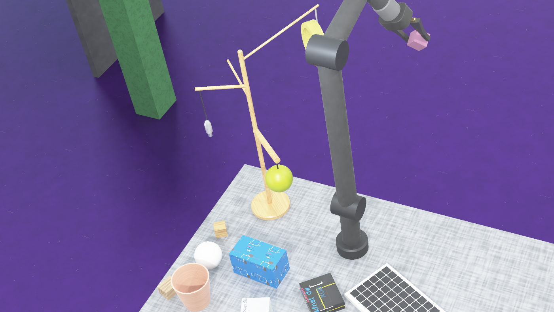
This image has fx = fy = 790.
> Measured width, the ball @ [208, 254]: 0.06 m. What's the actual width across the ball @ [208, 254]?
0.06 m
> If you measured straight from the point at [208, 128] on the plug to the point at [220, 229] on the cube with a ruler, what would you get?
about 0.28 m
